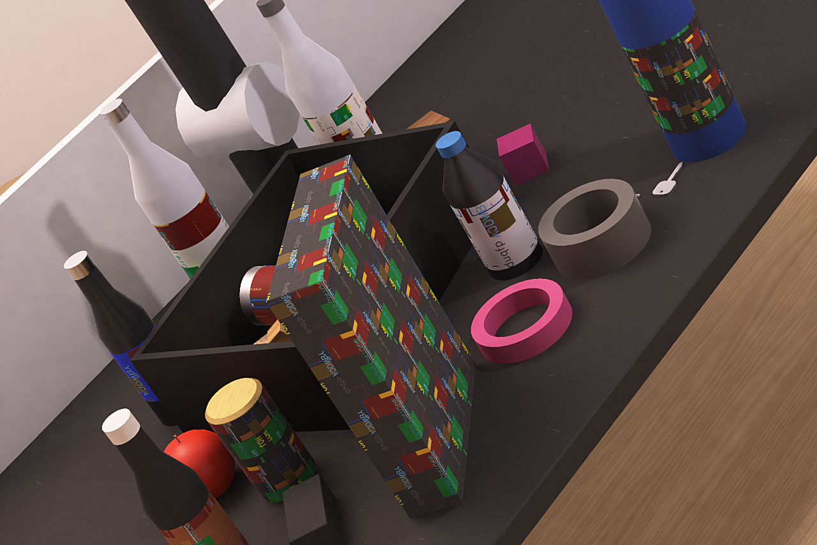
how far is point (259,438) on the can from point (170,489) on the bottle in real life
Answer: Approximately 15 cm
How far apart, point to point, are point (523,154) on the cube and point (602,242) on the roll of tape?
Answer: Approximately 27 cm
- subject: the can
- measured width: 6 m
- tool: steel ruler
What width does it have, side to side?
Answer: That 6 m doesn't fit this picture. I'd estimate 6 cm.
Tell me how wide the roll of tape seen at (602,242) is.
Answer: Approximately 11 cm
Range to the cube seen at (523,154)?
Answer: Approximately 203 cm
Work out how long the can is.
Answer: Approximately 12 cm
